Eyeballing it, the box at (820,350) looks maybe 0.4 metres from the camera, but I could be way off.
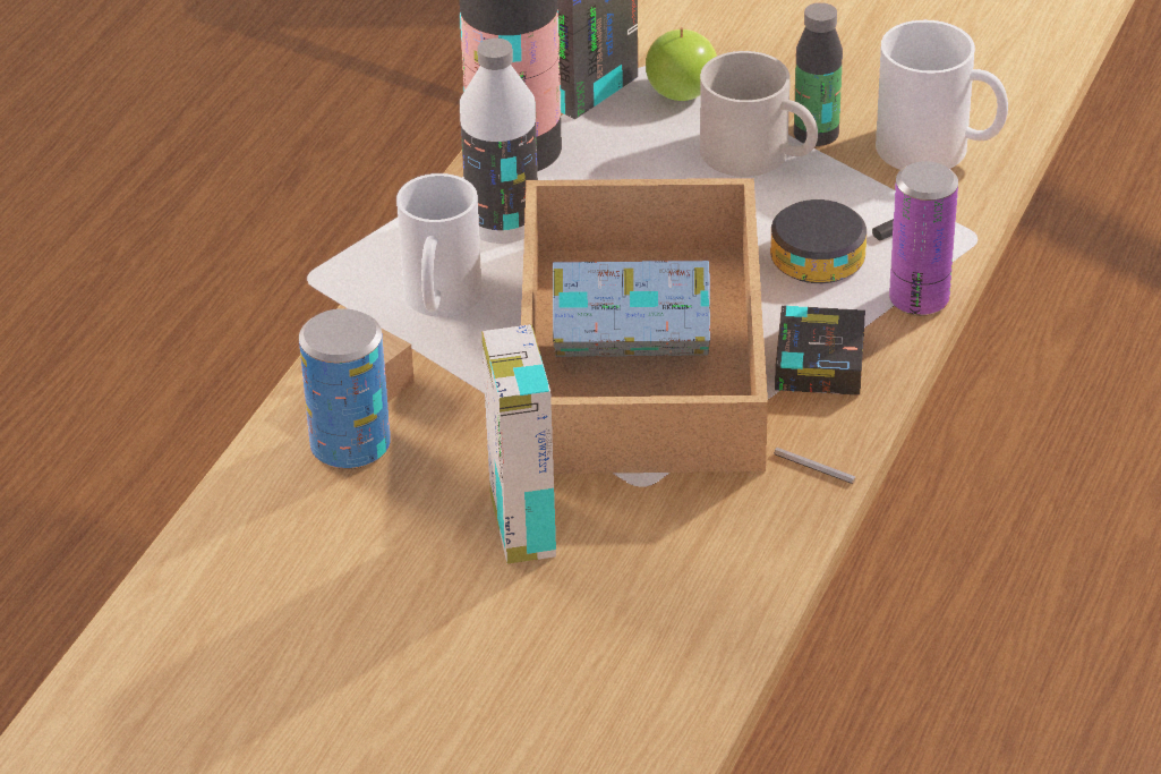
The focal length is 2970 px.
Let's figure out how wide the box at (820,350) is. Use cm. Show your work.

Depth ≈ 250.8 cm
Endpoints: (777, 347), (862, 352)
Size in the image = sqrt((862 - 777)^2 + (352 - 347)^2) = 85 px
Physical size = depth * size in the image / focal length = 250.8 * 85 / 2970 = 7.2 cm
